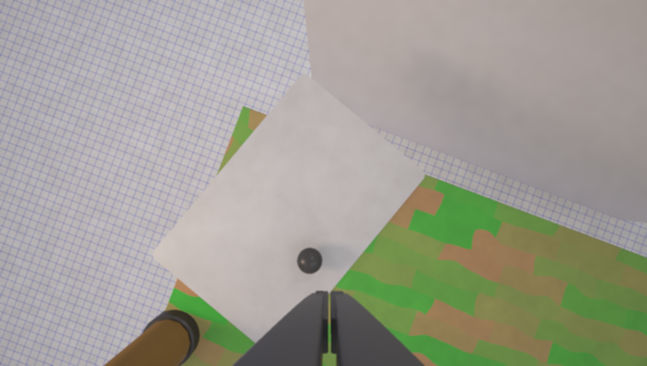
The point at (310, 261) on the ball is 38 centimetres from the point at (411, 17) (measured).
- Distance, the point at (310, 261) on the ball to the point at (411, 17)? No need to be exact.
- 38 centimetres
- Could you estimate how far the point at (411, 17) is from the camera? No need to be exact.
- Approx. 39 centimetres
